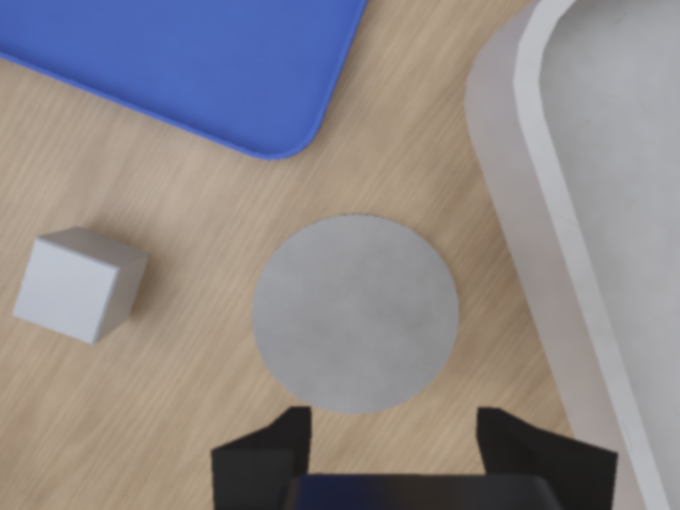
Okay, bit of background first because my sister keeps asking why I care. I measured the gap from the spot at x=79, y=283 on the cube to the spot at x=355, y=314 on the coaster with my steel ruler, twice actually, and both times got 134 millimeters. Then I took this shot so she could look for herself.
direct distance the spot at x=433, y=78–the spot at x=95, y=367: 238 millimeters.
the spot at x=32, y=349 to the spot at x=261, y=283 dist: 132 millimeters.
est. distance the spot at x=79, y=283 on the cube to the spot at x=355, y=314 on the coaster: 134 millimeters.
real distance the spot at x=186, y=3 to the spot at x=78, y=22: 54 millimeters.
